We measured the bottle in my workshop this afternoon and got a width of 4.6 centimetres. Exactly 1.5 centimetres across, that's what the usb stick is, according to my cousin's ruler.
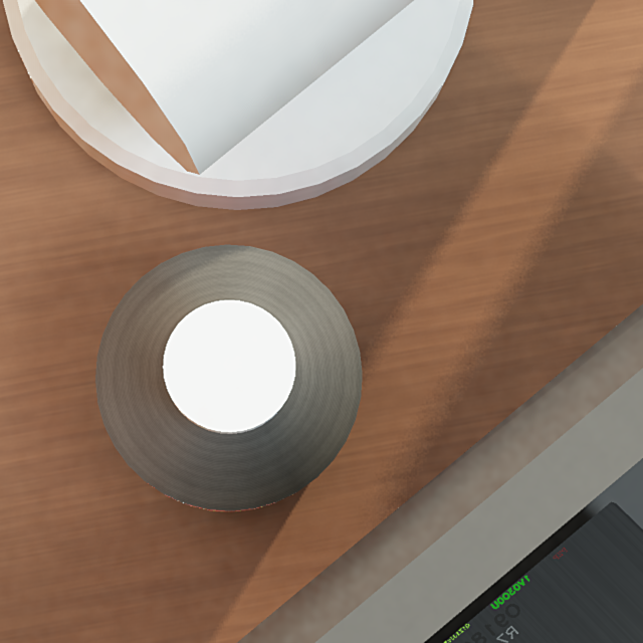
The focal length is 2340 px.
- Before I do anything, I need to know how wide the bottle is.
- 4.6 centimetres
